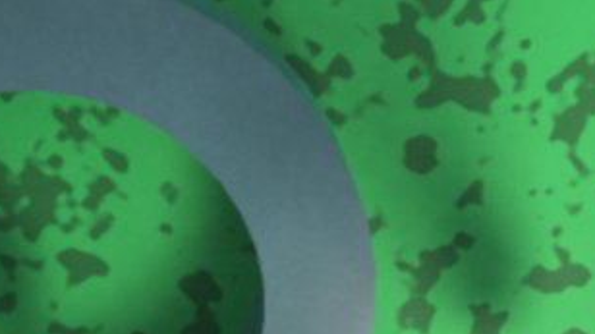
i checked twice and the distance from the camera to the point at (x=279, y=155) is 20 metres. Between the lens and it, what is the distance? About 0.133 metres, going by the photo. Is 20 metres a typo?
